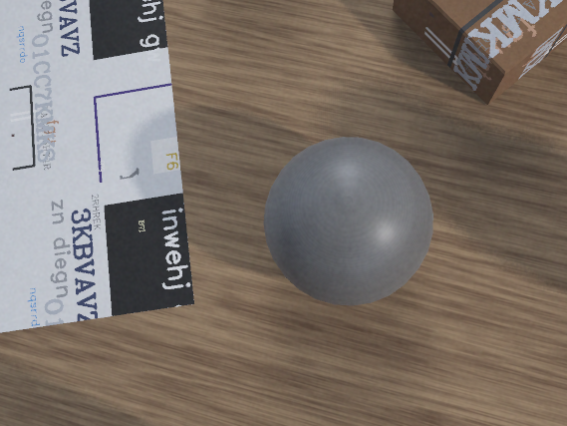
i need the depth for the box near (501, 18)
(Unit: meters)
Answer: around 0.232 m
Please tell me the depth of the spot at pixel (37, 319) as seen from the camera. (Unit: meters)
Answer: around 0.252 m
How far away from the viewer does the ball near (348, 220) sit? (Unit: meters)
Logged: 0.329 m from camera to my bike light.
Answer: around 0.193 m
